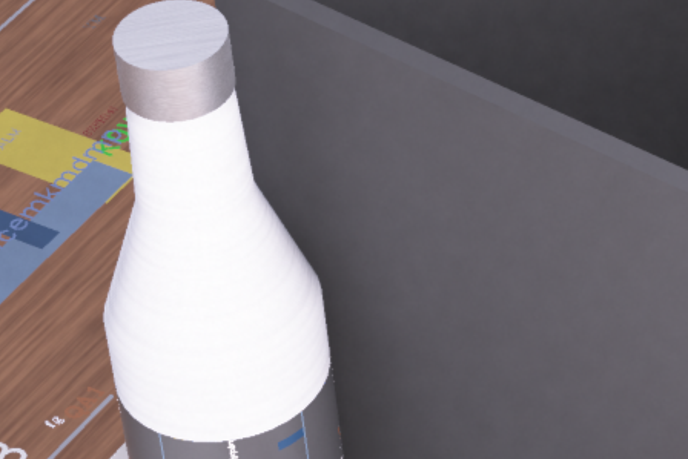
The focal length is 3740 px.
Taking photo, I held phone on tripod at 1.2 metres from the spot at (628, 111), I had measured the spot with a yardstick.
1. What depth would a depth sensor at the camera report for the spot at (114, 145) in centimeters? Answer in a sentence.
The spot at (114, 145) is at a depth of 256.7 cm.
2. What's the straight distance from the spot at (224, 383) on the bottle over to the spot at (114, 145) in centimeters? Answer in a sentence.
The direct distance between the spot at (224, 383) on the bottle and the spot at (114, 145) works out to 155.6 cm.
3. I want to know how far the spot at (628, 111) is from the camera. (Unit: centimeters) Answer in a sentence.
Relative to the camera, the spot at (628, 111) sits at a depth of 120 cm.
